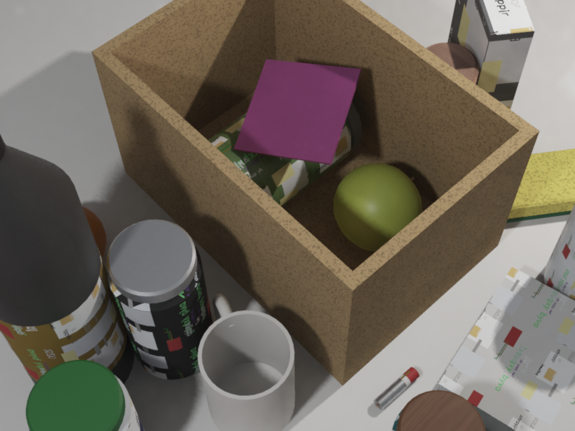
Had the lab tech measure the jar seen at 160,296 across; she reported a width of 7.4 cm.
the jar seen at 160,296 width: 7.4 cm
